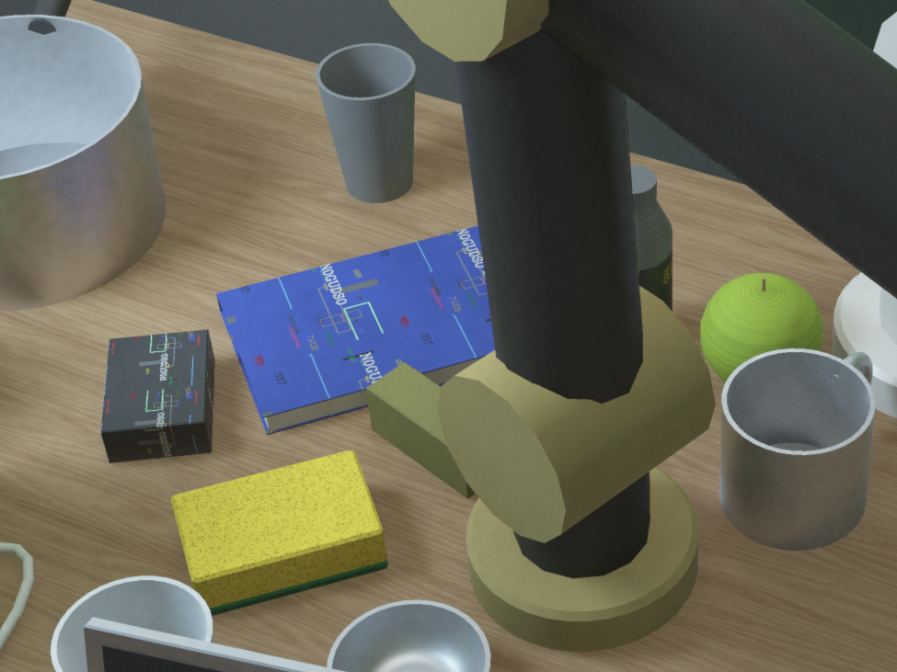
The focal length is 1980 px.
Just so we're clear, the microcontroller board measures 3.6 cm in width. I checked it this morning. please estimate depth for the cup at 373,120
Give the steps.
Real size ≈ 6.0 cm
Opposite edges: (328, 123), (413, 123)
Size in pixels = 413 − 328 = 85 px
Distance from the camera = focal length × real size ÷ size in pixels = 1980 × 6.0 ÷ 85 = 139.8 cm
